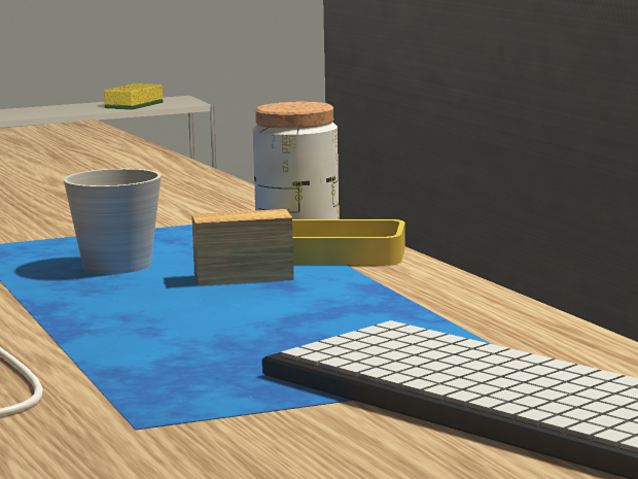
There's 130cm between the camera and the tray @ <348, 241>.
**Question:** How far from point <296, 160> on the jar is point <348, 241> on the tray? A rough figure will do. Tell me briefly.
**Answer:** Straight line: 10cm.

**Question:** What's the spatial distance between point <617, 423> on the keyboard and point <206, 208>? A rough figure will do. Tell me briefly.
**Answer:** It comes to 70cm.

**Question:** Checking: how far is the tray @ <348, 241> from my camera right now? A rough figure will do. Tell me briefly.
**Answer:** 130cm, going by the figure you gave.

